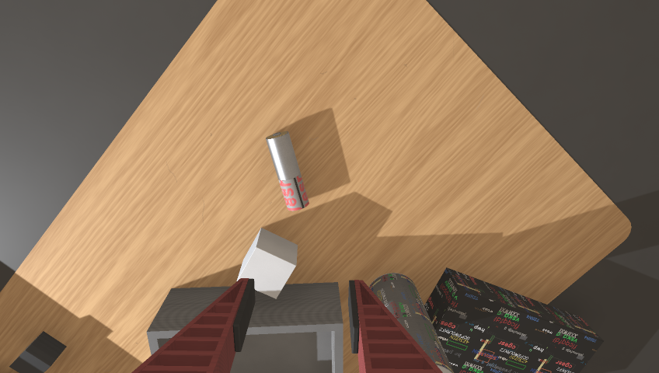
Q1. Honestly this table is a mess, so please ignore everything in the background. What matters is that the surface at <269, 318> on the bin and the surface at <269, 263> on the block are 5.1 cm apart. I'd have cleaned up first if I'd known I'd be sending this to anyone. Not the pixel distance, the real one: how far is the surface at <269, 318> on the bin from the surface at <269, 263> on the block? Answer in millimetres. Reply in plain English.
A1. Straight-line distance, the surface at <269, 318> on the bin to the surface at <269, 263> on the block: 51 mm.

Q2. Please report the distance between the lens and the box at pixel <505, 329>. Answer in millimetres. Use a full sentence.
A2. In camera coordinates, the box at pixel <505, 329> has a depth of 395 mm.

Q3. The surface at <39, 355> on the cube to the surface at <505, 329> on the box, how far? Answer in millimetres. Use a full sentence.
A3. The surface at <39, 355> on the cube and the surface at <505, 329> on the box are 465 mm apart.

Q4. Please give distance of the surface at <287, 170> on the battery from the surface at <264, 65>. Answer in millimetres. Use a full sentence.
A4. The vector from the surface at <287, 170> on the battery to the surface at <264, 65> has a length of 92 mm.

